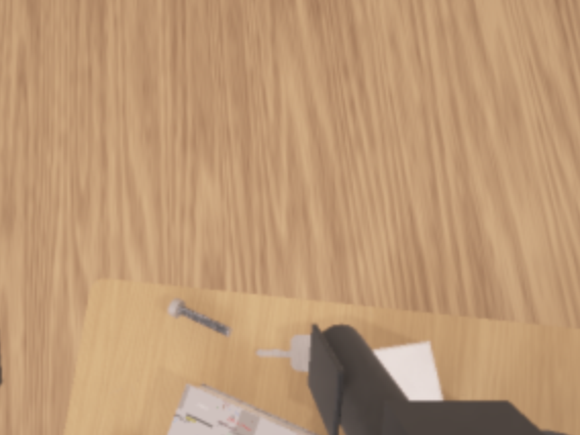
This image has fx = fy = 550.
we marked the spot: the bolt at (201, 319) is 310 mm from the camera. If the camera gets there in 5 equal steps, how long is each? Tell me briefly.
It works out to 62 mm.
